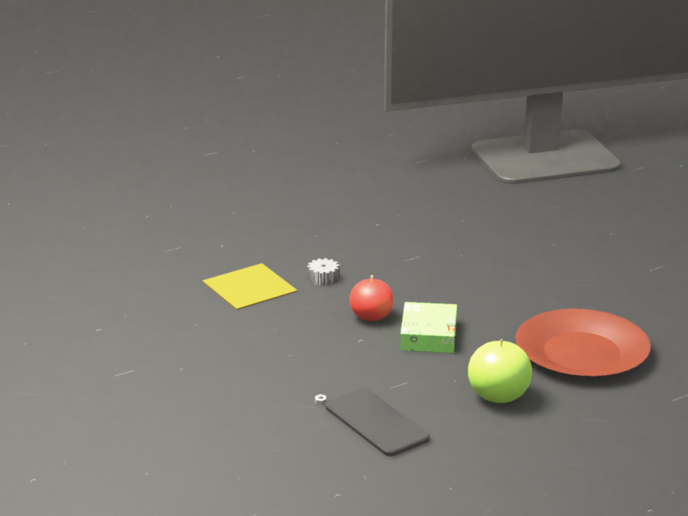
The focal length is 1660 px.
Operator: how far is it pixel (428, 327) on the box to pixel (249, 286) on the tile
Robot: Around 0.3 meters.
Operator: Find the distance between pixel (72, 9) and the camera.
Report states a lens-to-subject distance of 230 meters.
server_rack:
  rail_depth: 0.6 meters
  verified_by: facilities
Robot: 230 meters can't be right. It looks like about 3.53 meters.
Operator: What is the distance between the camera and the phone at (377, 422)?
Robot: Around 2.08 meters.
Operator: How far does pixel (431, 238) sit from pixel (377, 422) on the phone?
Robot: Around 0.54 meters.
